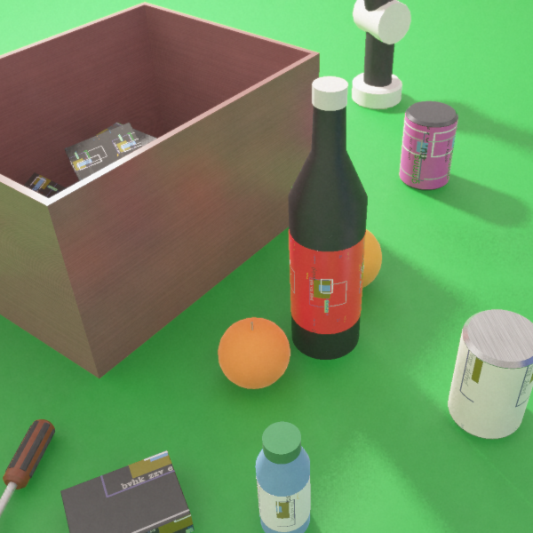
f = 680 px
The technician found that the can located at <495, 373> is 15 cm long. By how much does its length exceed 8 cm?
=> 7 cm
